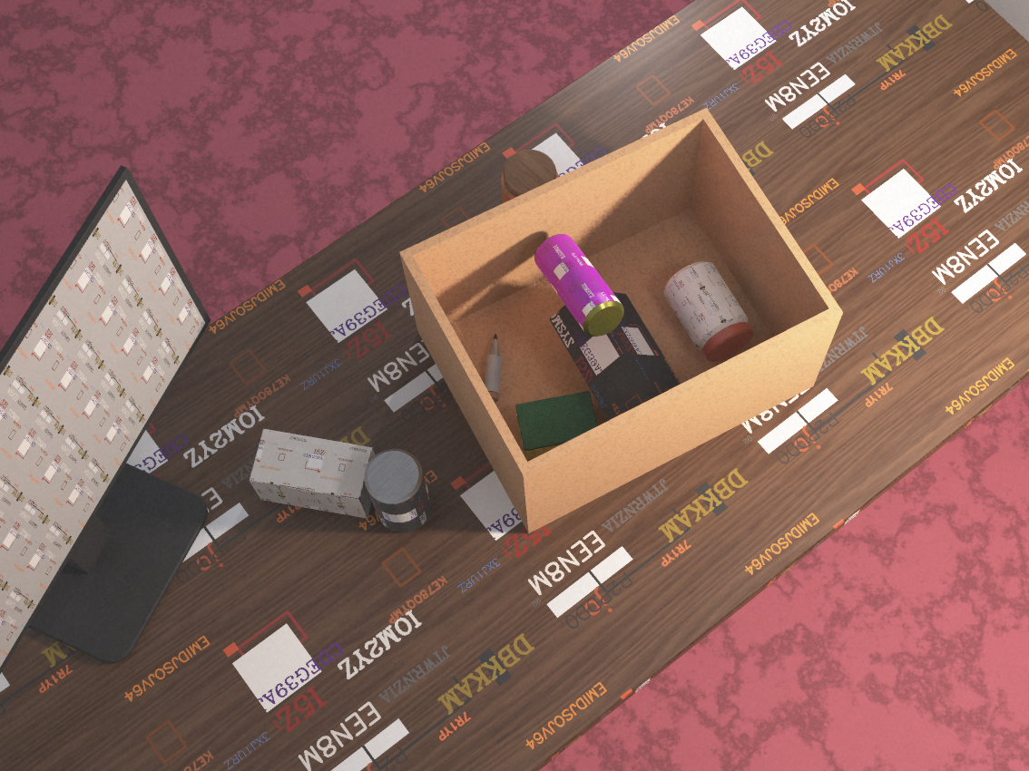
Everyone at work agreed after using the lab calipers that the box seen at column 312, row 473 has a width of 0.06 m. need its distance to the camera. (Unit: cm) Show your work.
Real span = 6.0 cm (as stated)
Edges: (307, 507), (319, 438)
Span in the image = √((319 - 307)² + (507 - 438)²) = 70 px
Focal length ≈ 1490 px
Depth = focal length × real span / span in the image = 1490 × 6.0 / 70 = 127.7 cm
